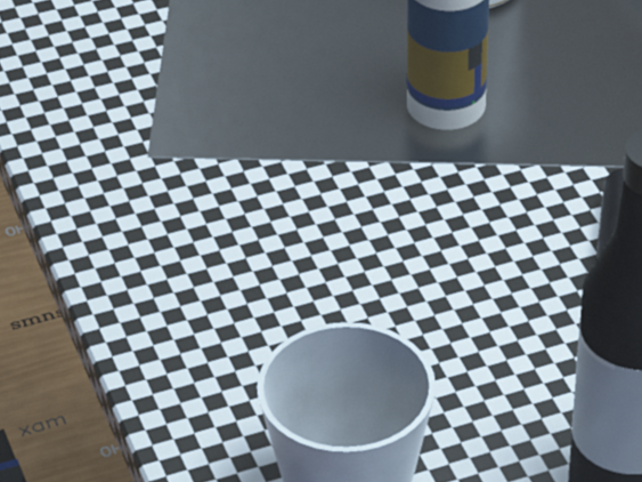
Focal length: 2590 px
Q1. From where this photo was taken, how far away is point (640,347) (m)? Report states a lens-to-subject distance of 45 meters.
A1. 45 meters can't be right. It looks like about 1.24 meters.

